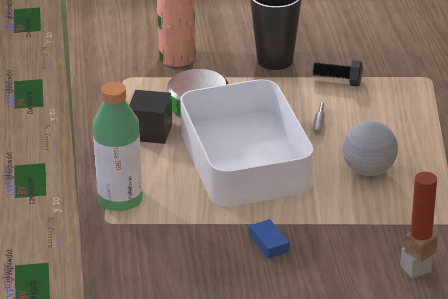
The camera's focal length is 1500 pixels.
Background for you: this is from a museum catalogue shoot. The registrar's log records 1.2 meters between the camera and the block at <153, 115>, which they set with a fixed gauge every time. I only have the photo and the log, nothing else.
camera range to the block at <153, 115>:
1.2 meters
